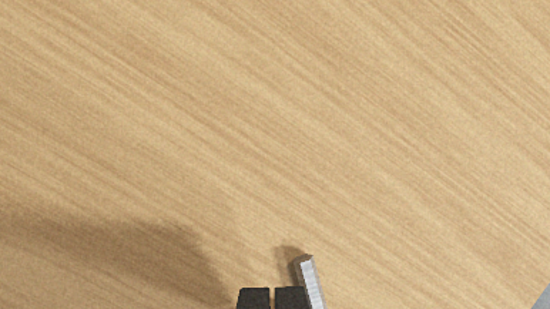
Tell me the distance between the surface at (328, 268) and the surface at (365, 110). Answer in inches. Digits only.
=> 1.8
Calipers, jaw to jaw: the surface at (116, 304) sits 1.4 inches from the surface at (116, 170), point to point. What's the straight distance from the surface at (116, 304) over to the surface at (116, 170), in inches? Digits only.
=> 1.4
